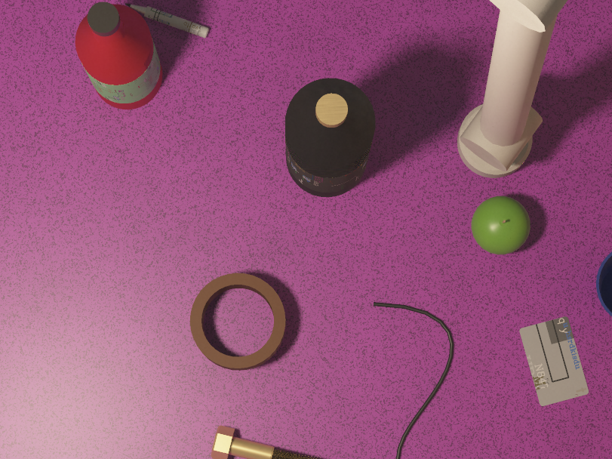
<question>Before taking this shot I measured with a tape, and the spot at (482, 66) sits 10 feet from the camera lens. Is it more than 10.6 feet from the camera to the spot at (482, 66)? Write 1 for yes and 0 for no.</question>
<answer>0</answer>
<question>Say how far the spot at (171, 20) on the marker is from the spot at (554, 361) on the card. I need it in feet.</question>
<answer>2.4 feet</answer>
